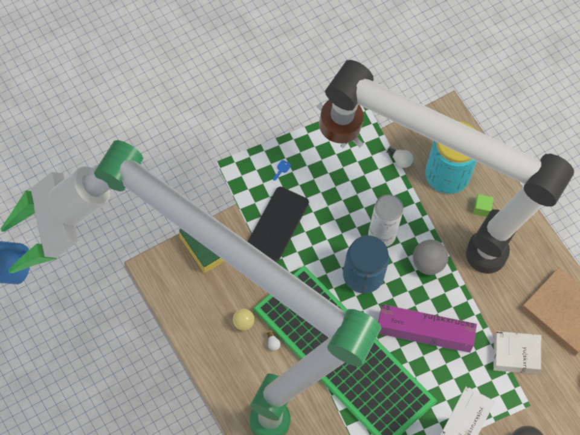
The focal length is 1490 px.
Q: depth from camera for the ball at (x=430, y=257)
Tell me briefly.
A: Looks like 2.78 m.
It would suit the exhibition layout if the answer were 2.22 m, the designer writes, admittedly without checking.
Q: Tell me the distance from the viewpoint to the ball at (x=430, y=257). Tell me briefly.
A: 2.78 m.
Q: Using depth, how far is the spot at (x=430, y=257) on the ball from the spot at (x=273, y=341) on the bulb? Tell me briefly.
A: Around 0.33 m, point to point.
